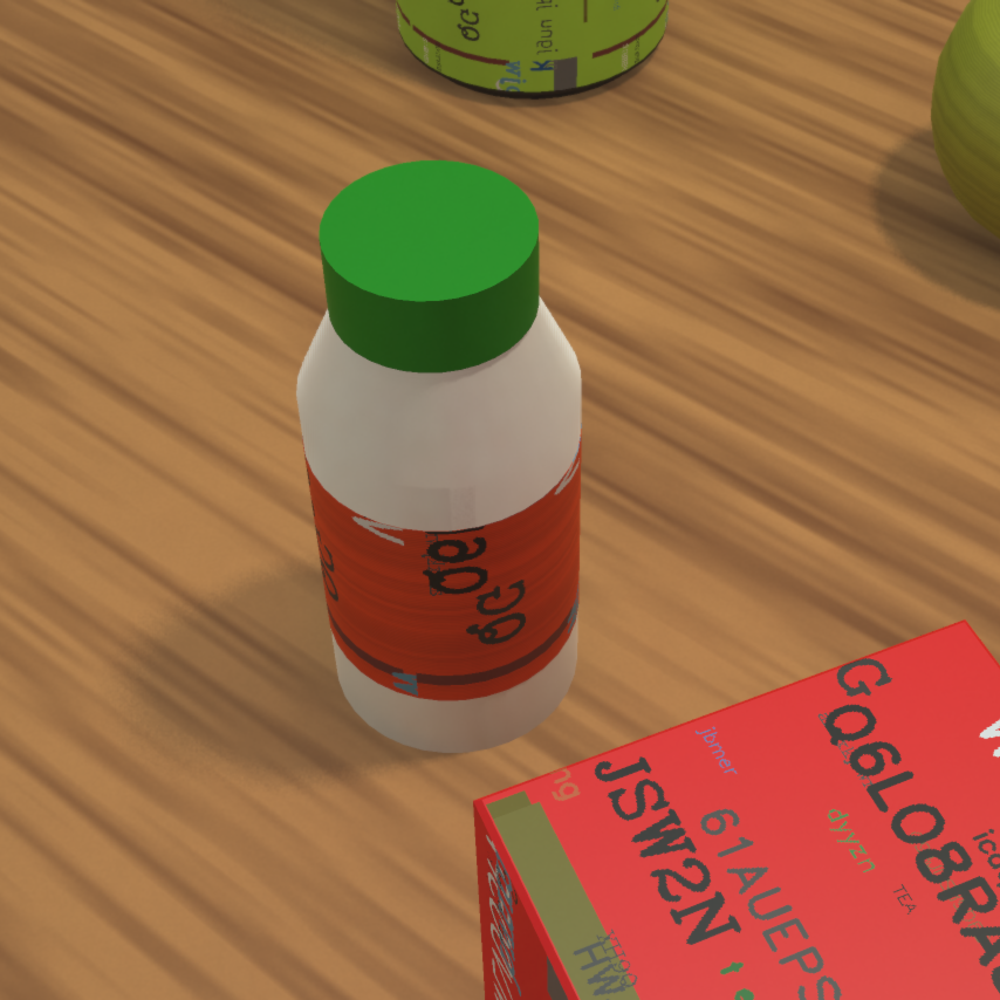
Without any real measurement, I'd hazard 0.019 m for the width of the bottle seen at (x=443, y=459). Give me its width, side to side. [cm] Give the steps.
Distance: about 26.7 cm
Edge pixels: (305, 456), (580, 456)
Apparent size = 580 - 305 = 275 px
Focal length: about 1810 px
Real size = distance * apparent size / focal length = 26.7 * 275 / 1810 = 4.1 cm
